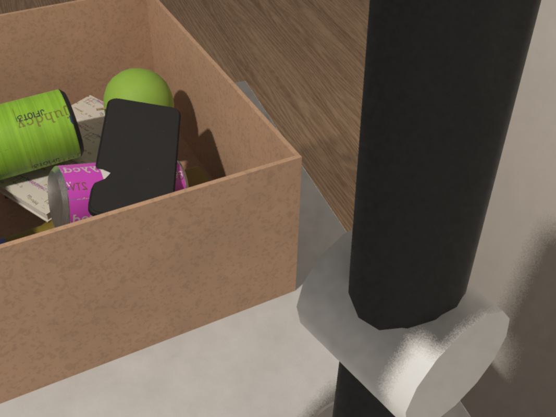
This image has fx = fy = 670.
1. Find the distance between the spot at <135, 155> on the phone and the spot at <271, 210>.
roughly 148 millimeters
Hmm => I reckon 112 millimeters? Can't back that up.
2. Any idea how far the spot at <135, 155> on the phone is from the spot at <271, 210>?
roughly 148 millimeters
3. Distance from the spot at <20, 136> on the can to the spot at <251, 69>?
roughly 1678 millimeters
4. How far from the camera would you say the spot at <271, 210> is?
roughly 595 millimeters
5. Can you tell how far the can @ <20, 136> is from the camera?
roughly 659 millimeters
